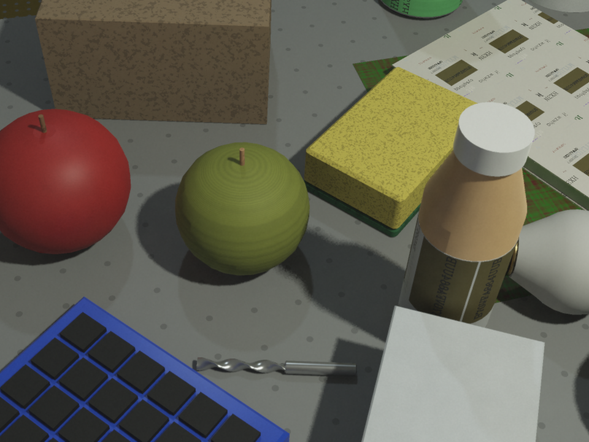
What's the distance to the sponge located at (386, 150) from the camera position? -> About 482 mm.
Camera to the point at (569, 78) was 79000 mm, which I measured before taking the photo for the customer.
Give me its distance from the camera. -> It looks closer to 567 mm, so I'd double-check that 79000 mm.
